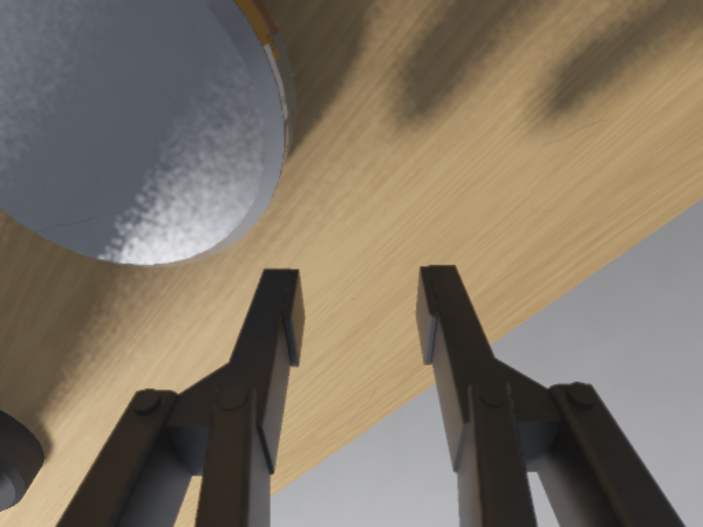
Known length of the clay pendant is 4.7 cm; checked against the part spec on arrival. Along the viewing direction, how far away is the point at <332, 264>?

It's 16.3 cm away.

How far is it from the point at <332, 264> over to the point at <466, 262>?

Around 5.1 cm, point to point.

